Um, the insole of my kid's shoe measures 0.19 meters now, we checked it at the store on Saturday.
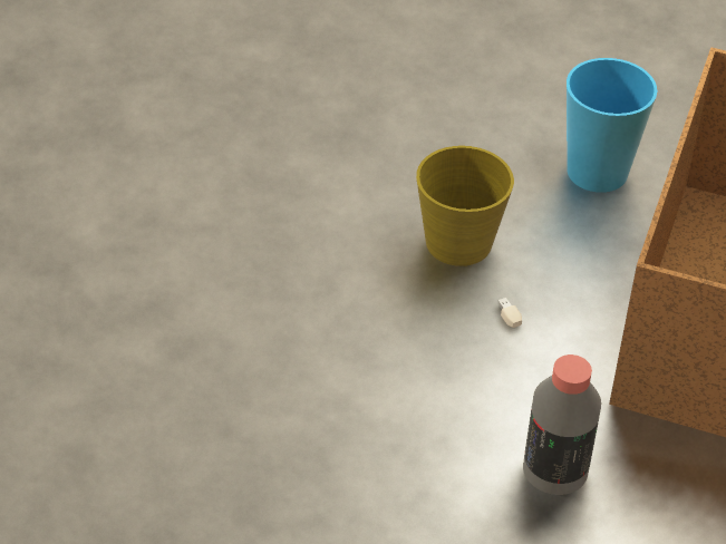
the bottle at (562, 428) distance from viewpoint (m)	1.39
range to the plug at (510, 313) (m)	1.58
